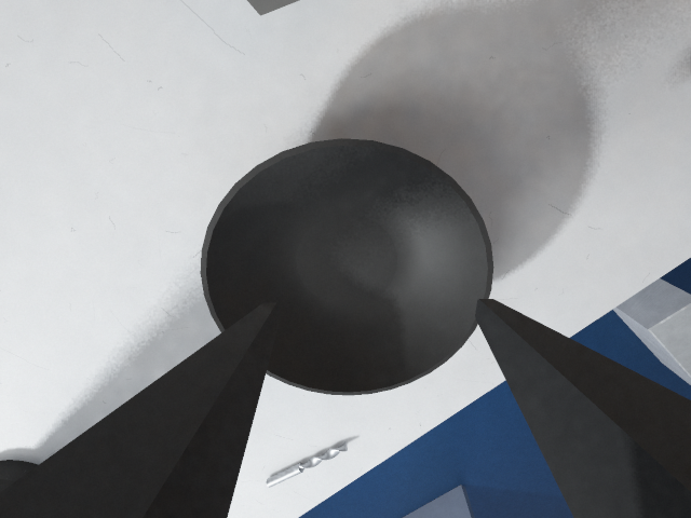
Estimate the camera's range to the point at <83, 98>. 16.4 centimeters
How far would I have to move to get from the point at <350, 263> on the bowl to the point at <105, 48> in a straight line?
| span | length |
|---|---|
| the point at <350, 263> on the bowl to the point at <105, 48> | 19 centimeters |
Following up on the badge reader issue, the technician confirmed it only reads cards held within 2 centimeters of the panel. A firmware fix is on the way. 19 centimeters
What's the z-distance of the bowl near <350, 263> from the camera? 22 centimeters
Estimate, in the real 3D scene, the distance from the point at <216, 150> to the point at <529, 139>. 19.5 centimeters
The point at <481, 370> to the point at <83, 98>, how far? 34.7 centimeters
